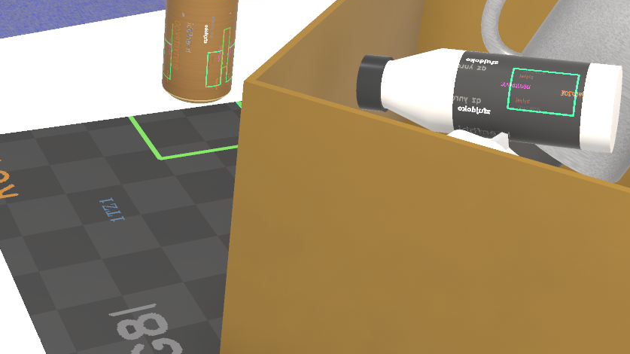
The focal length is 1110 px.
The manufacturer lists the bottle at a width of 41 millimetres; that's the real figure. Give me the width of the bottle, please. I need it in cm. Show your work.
Actual size = 4.1 cm (your figure)
No estimate is needed, so the answer is 4.1 cm.
